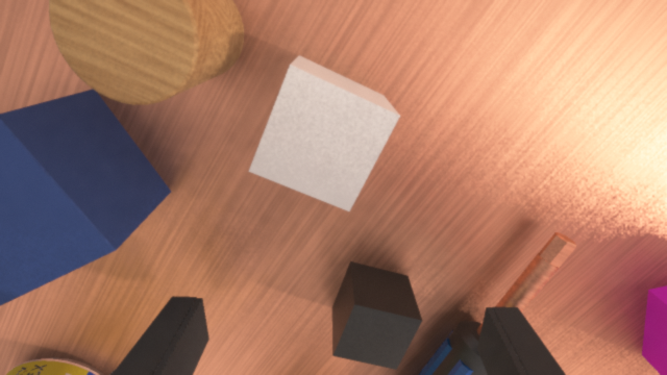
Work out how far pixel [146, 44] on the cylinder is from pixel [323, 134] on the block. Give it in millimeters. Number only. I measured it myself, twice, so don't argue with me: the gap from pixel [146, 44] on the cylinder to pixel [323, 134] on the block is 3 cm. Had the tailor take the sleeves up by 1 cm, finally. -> 30
